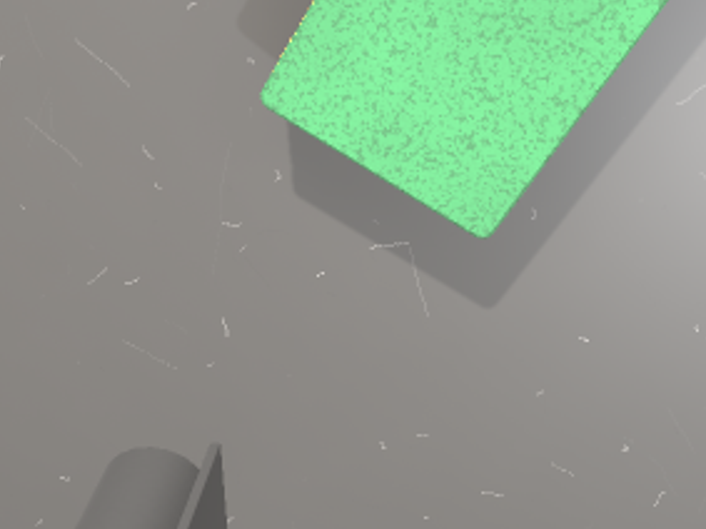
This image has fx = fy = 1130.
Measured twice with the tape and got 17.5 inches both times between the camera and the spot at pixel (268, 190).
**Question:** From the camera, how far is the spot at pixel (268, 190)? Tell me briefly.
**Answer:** The camera is separated from the spot at pixel (268, 190) by 17.5 inches.

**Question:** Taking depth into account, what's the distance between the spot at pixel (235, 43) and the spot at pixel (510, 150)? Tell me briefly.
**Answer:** Straight-line distance, the spot at pixel (235, 43) to the spot at pixel (510, 150): 4.4 inches.

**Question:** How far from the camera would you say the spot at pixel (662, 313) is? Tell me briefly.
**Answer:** The camera sees the spot at pixel (662, 313) at a depth of 17.6 inches.

